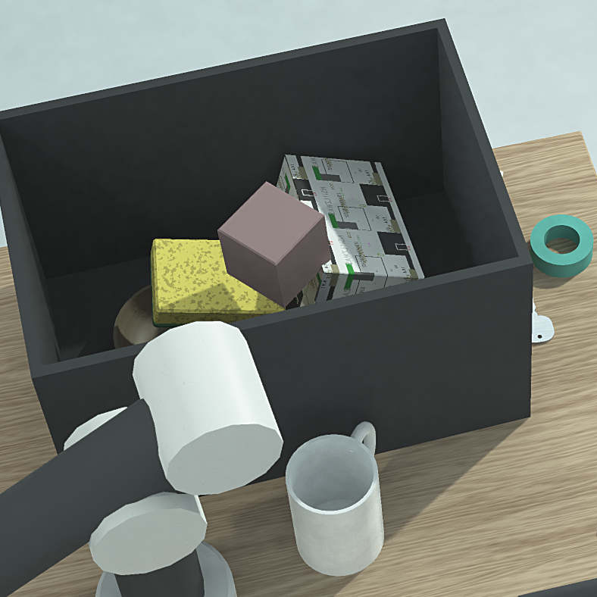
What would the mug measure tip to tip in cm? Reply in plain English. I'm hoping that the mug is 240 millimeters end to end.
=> Roughly 12 centimetres at its longest.
